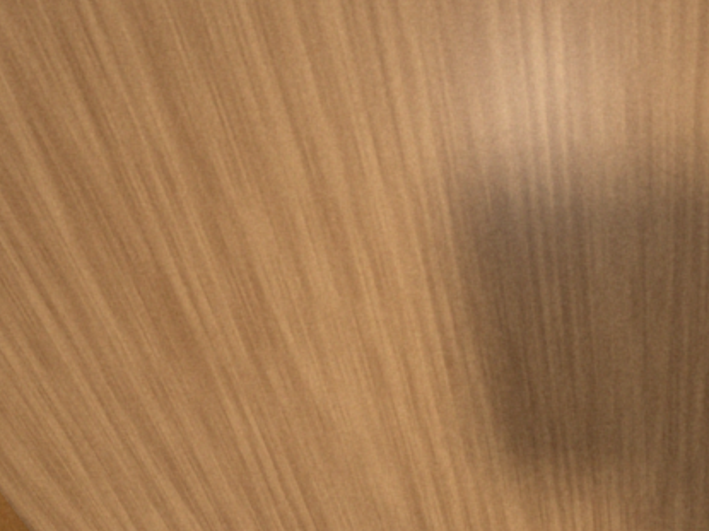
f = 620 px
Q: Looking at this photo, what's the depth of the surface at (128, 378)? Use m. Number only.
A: 0.091
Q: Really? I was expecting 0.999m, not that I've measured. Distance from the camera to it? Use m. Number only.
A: 0.091
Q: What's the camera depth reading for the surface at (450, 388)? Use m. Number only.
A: 0.078
